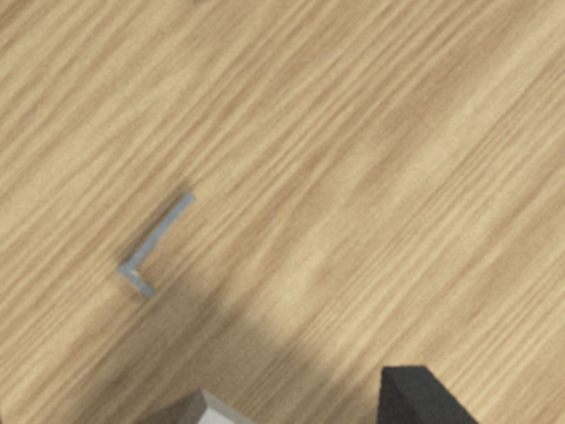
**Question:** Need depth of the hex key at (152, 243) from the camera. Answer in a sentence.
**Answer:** The depth of the hex key at (152, 243) is 19.2 cm.

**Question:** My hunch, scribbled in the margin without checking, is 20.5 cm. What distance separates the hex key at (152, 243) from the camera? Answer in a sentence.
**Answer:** The camera is separated from the hex key at (152, 243) by 19.2 cm.

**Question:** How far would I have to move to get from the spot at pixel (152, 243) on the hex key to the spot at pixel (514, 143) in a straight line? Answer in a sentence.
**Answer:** The segment joining the spot at pixel (152, 243) on the hex key and the spot at pixel (514, 143) has a length of 13.9 cm.

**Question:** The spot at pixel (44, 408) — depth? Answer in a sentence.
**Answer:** The spot at pixel (44, 408) sits 18 cm from the camera.

